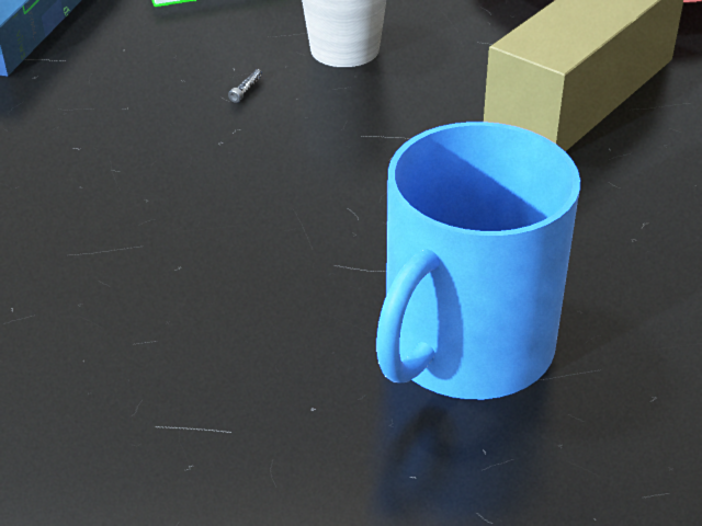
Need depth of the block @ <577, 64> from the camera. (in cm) 66.1
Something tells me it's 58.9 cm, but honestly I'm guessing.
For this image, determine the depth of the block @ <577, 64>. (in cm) 66.1
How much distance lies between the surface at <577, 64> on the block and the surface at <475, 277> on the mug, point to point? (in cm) 21.9
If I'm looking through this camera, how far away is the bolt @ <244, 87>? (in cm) 74.8
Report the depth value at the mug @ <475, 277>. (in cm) 49.7
